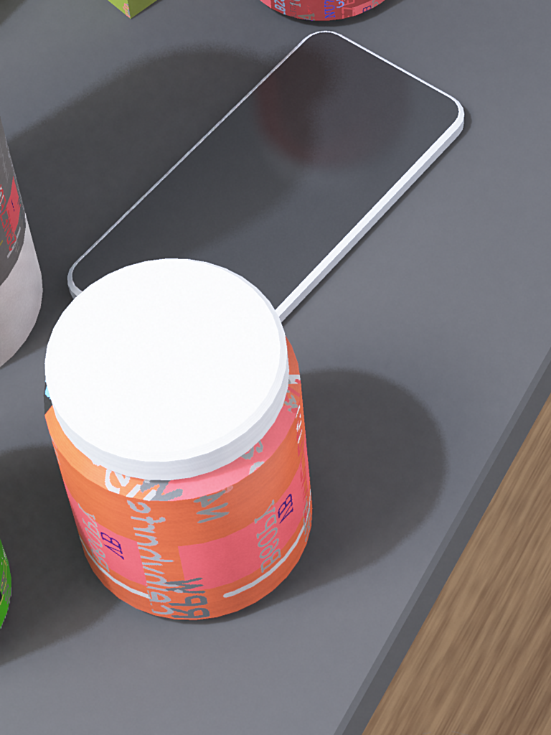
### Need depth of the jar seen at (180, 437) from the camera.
about 61.9 cm

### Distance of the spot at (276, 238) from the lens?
about 77.9 cm

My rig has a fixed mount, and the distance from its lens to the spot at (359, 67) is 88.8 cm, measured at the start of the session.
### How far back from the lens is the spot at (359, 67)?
88.8 cm

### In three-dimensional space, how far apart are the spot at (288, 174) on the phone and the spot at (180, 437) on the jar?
about 21.9 cm

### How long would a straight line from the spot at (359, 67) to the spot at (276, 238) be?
about 9.6 cm

